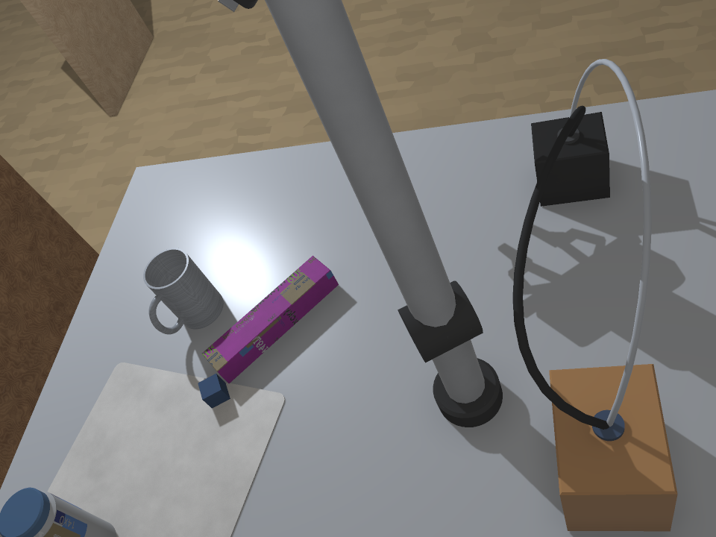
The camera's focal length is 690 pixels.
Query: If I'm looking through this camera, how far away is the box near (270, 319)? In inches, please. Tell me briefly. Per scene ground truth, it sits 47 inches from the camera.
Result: 47 inches from the camera.
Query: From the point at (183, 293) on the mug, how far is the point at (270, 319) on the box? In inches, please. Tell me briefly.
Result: Straight line: 6.5 inches.
